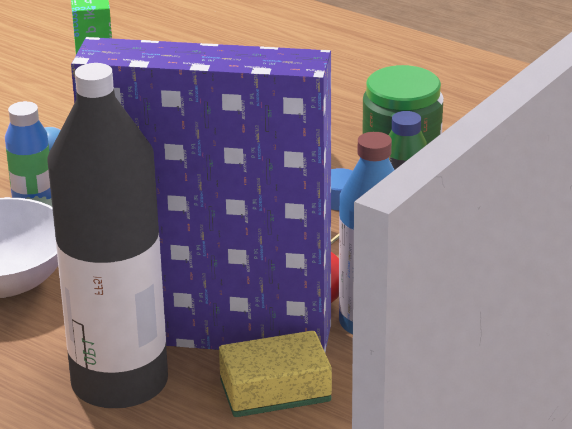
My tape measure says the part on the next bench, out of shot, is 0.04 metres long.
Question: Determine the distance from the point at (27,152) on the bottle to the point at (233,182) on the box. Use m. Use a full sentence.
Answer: Between the point at (27,152) on the bottle and the point at (233,182) on the box, the distance is 0.36 metres.

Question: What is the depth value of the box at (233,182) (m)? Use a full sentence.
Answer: In camera coordinates, the box at (233,182) has a depth of 1.43 metres.

